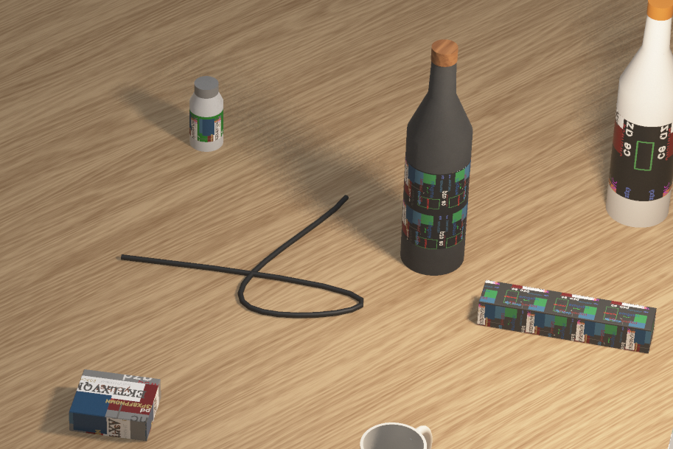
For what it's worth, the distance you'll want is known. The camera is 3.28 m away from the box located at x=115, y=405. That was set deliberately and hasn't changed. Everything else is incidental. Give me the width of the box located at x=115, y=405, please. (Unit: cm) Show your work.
Distance from the camera = 328.0 cm (your figure)
Endpoints: (74, 399), (156, 410)
Span in the image = √((156 − 74)² + (410 − 399)²) = 83 px
Focal length ≈ 2960 px
True span = distance from the camera × span in the image ÷ focal length = 328.0 × 83 ÷ 2960 = 9.2 cm
